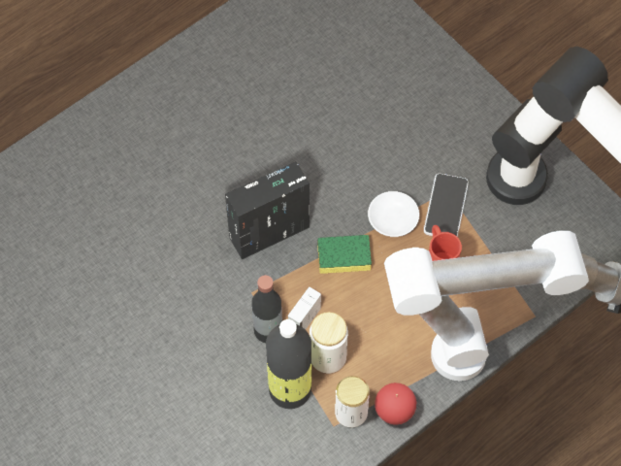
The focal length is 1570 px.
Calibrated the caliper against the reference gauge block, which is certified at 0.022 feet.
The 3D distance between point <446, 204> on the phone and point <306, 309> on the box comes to 1.4 feet.
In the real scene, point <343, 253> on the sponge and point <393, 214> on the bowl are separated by 0.5 feet, point to point.
